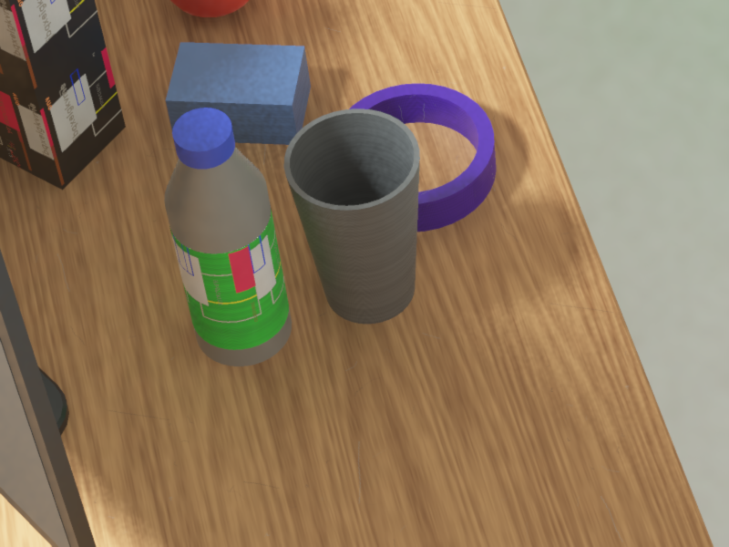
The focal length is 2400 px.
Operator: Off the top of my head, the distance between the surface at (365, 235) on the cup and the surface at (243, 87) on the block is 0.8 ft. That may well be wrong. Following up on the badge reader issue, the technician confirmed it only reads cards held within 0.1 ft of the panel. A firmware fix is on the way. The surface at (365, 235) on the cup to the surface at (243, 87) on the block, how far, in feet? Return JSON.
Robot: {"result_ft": 0.6}
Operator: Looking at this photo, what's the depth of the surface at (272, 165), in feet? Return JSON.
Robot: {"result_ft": 4.6}
